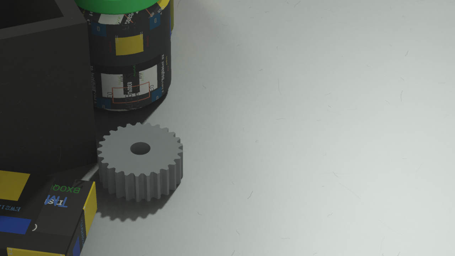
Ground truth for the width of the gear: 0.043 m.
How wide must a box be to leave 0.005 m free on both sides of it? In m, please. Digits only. 0.053
